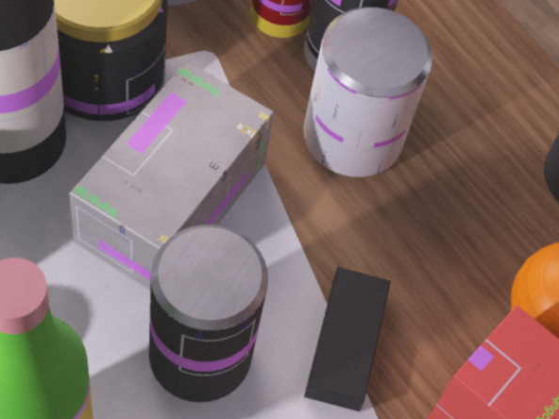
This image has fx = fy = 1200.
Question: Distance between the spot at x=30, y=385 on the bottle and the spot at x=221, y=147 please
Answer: approx. 24.3 centimeters

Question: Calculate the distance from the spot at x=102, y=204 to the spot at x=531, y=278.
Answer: approx. 27.8 centimeters

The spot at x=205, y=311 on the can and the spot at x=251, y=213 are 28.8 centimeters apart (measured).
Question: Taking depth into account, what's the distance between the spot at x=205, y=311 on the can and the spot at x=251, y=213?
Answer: 28.8 centimeters

